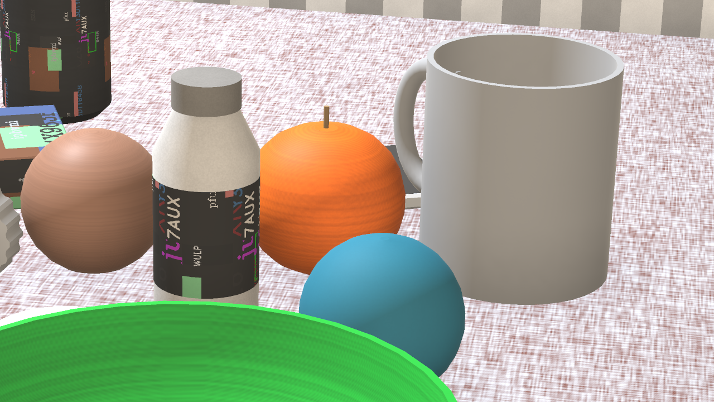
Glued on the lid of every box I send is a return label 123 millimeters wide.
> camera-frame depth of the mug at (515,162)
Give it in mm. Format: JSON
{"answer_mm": 840}
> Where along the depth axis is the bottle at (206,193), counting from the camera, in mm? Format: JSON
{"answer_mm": 806}
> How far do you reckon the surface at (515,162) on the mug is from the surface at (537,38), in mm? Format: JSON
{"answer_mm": 92}
